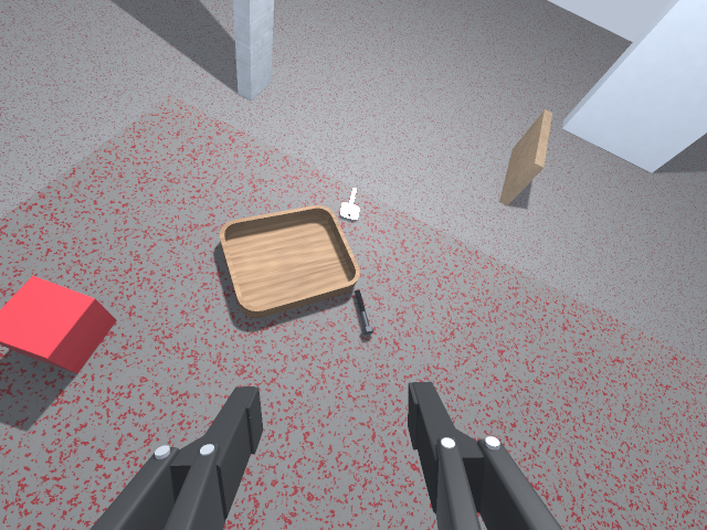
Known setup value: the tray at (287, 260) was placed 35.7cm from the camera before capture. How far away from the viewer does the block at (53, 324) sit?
24cm.
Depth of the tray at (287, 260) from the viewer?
35.7cm.
